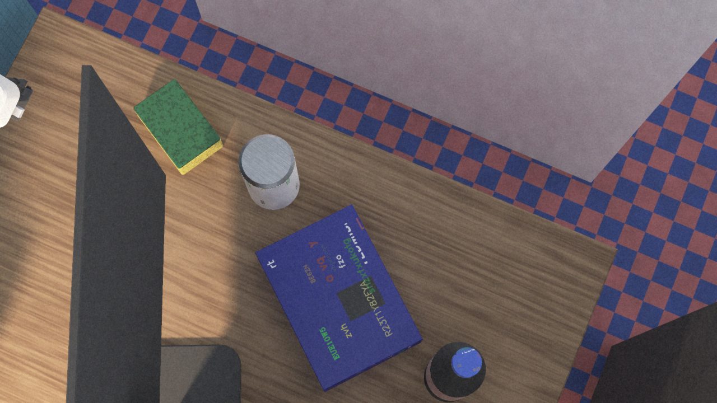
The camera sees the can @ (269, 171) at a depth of 1.261 m.
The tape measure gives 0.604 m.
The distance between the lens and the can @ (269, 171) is 0.604 m.
